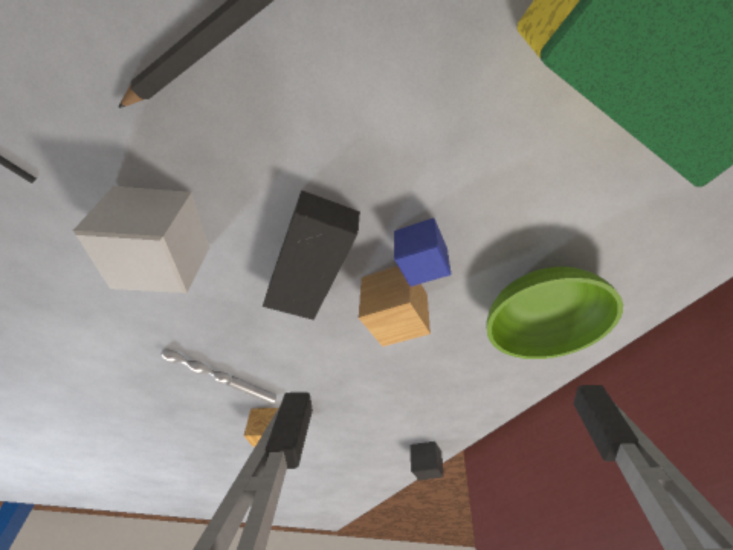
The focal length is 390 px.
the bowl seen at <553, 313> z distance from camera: 25.5cm
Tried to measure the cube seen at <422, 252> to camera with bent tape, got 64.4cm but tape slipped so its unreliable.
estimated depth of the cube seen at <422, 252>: 19.5cm
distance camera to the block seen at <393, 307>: 21.4cm
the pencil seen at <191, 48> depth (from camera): 15cm
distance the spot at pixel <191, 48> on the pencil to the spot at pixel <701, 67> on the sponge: 17.4cm
